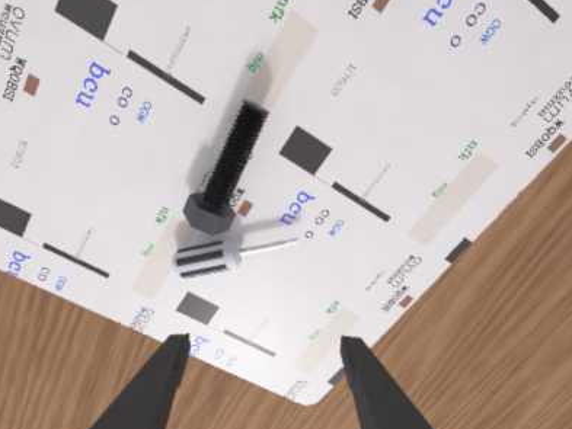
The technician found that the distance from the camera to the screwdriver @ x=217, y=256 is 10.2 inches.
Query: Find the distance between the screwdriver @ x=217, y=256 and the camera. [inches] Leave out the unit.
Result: 10.2
